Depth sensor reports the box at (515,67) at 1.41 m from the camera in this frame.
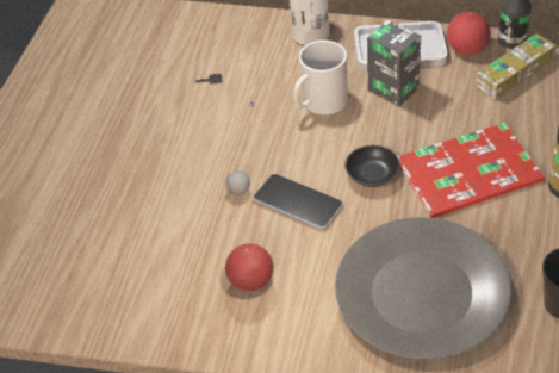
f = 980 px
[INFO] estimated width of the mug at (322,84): 0.07 m.
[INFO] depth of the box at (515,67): 1.41 m.
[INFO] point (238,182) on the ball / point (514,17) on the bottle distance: 0.48 m.
